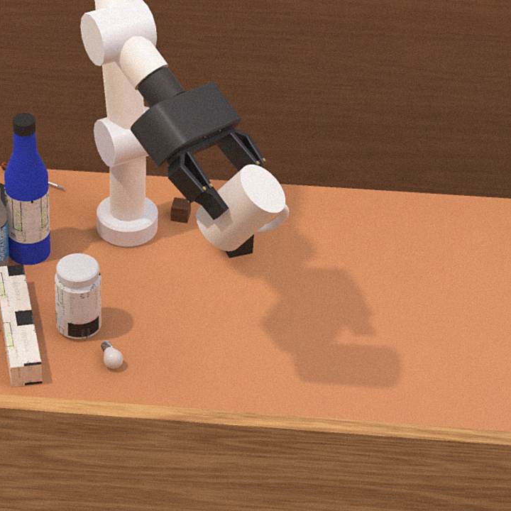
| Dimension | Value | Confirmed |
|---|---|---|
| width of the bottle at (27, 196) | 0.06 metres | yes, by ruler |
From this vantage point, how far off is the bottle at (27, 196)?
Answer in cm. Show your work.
Real size ≈ 6.0 cm, as given
Edge pixels: (5, 190), (48, 188)
Size in pixels = √((48 − 5)² + (190 − 188)²) = 43 px
Focal length ≈ 1720 px
Distance = focal length × real size ÷ size in pixels = 1720 × 6.0 ÷ 43 = 240.0 cm
